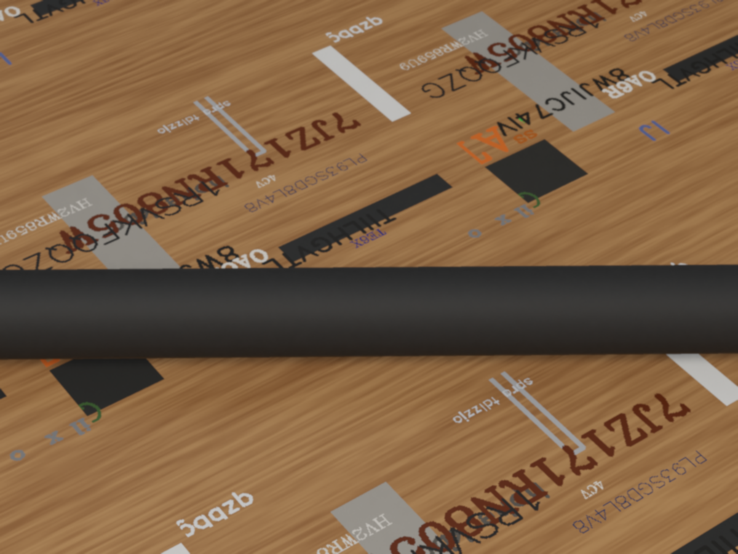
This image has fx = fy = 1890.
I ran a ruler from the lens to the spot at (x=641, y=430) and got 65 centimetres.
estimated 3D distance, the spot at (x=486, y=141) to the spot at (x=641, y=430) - 17 centimetres
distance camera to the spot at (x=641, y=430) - 65 centimetres
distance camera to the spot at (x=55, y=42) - 81 centimetres
